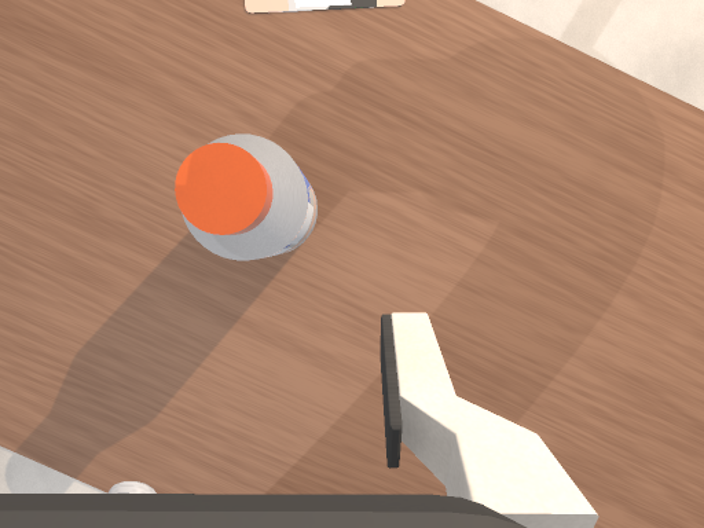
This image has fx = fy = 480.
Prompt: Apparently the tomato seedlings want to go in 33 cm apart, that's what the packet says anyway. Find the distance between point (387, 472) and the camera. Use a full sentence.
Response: The depth of point (387, 472) is 27.1 cm.

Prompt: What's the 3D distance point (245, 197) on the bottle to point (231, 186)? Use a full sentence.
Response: From point (245, 197) on the bottle to point (231, 186) it is 0.6 cm.

